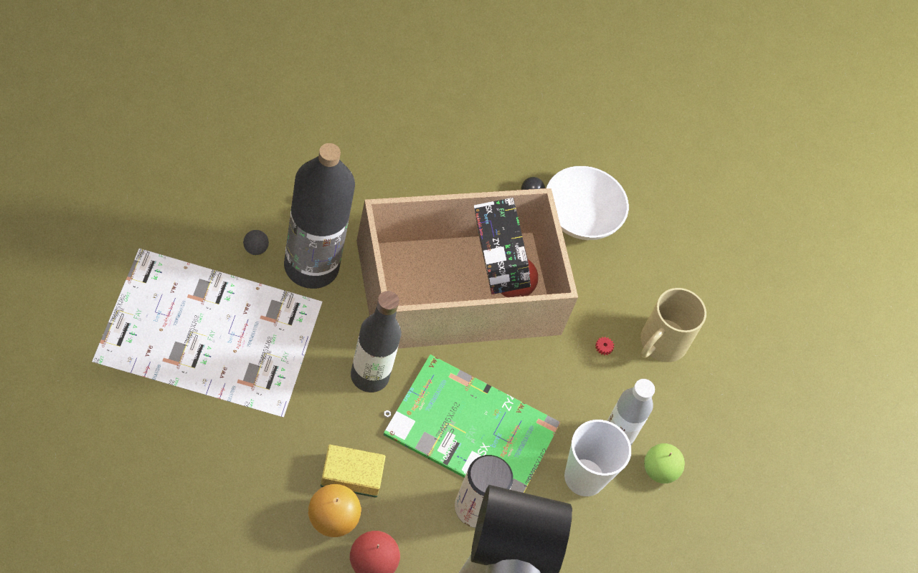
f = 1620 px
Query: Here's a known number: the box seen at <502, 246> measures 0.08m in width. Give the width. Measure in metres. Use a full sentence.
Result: In reality, the box seen at <502, 246> is 0.08m wide.
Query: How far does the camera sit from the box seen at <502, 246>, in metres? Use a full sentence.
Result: Along the camera's viewing axis, the box seen at <502, 246> is 3.11m out.
